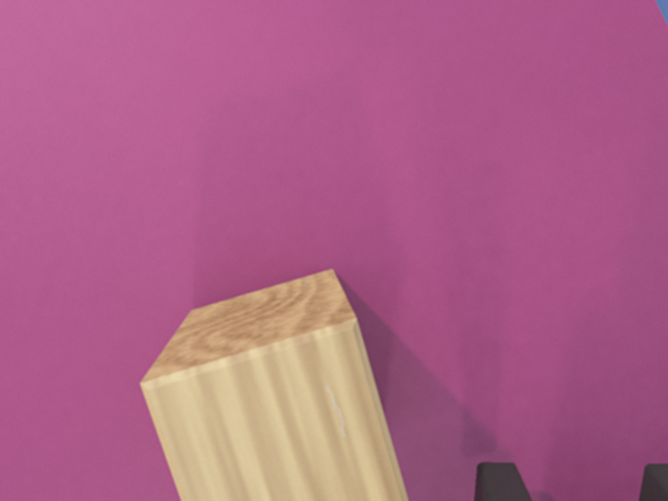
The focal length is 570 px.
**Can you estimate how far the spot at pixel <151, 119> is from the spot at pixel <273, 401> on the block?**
6.1 cm

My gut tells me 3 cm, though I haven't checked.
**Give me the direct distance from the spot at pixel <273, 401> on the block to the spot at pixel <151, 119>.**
6.1 cm

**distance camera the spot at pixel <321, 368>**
7.3 cm

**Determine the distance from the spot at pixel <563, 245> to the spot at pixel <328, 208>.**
4.9 cm

